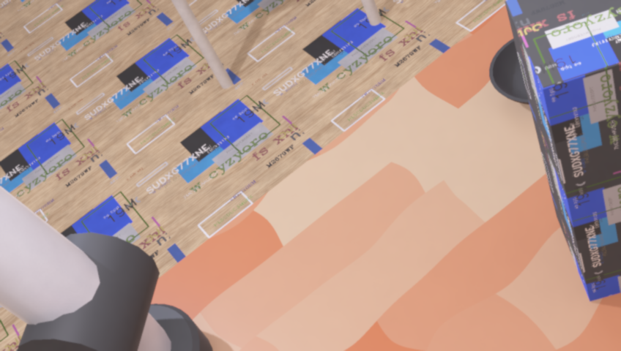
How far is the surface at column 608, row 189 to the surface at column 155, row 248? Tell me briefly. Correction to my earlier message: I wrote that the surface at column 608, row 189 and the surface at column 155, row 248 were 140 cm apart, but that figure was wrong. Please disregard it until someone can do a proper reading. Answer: Just about 149.2 cm.
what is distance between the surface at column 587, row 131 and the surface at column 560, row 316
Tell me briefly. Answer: Close to 17.1 cm.
